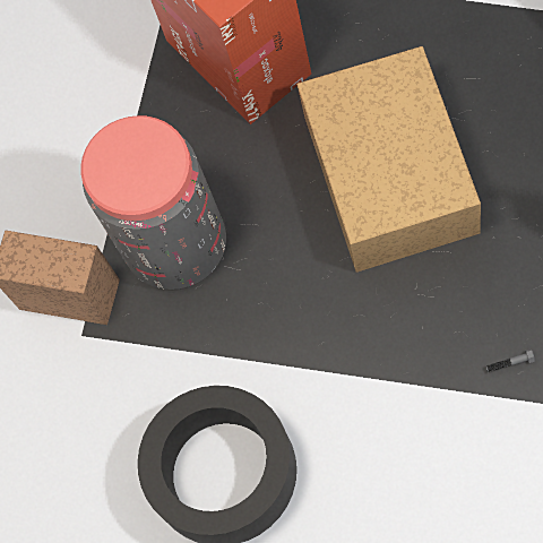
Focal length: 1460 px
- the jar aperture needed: 0.077 m.
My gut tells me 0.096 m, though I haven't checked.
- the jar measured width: 0.077 m.
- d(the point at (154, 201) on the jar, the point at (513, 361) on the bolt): 0.299 m.
